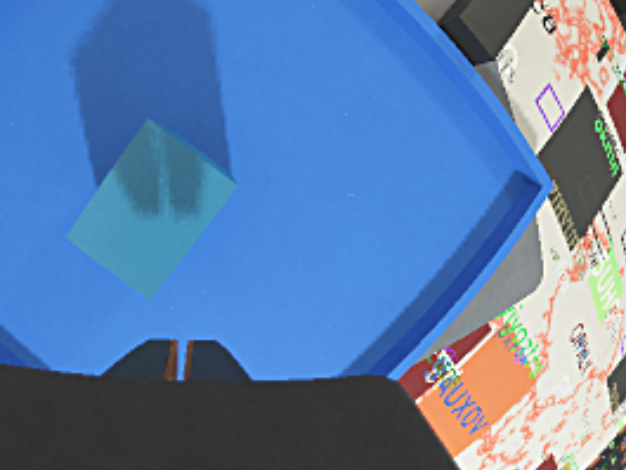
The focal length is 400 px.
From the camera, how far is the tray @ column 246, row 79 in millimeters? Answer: 182 mm.
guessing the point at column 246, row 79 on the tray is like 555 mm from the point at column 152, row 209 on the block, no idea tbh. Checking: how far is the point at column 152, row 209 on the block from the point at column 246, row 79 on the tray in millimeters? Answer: Just about 86 mm.
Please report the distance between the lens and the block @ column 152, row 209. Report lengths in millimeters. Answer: Around 134 mm.
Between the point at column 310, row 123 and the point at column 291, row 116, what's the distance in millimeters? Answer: Roughly 10 mm in a straight line.
